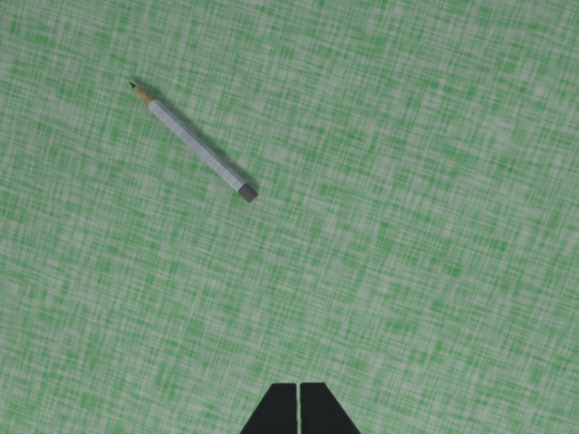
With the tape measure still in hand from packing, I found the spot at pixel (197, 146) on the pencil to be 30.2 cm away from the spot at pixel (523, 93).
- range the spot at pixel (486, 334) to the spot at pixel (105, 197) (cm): 39.5
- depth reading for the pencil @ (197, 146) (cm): 39.7
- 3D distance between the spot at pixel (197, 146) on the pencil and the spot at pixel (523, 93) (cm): 30.2
